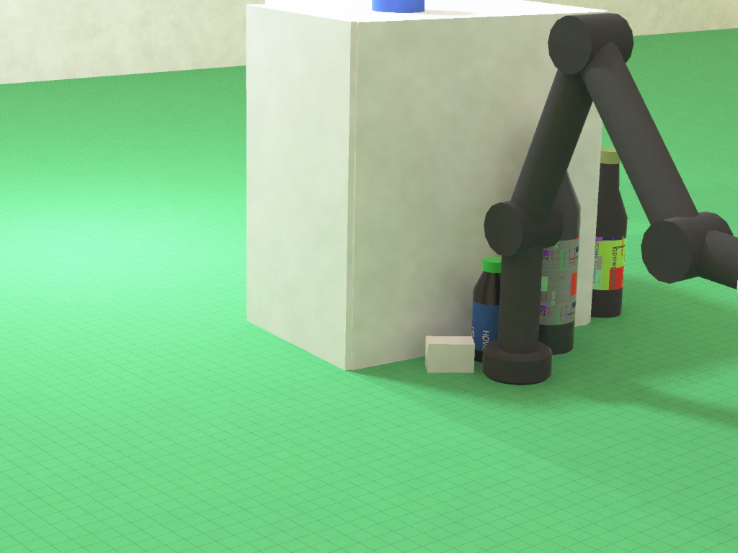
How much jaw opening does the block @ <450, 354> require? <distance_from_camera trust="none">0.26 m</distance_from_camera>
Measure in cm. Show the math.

Distance: about 181.2 cm
Edge pixels: (425, 354), (473, 354)
Size in the image = 473 - 425 = 48 px
Focal length: about 1480 px
Real size = distance * size in the image / focal length = 181.2 * 48 / 1480 = 5.9 cm
